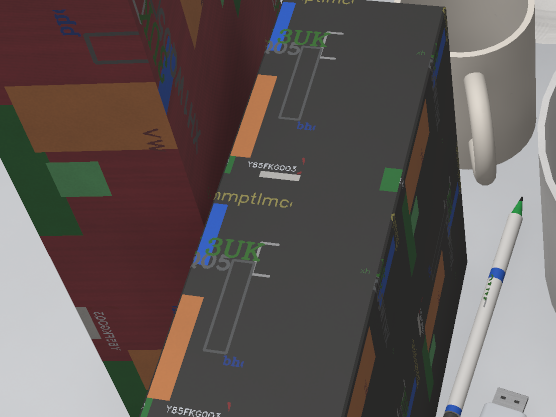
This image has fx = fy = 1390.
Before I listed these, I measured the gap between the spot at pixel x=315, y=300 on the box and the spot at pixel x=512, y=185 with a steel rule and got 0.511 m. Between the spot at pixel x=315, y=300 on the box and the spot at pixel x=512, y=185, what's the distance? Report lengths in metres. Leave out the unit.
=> 0.511
